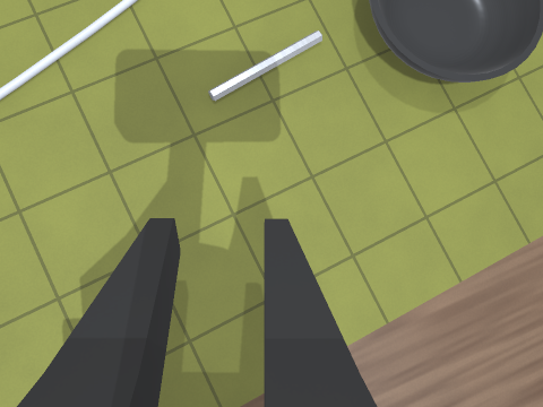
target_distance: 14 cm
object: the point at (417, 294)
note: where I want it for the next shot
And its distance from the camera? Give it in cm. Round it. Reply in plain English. Estimated at 20 cm.
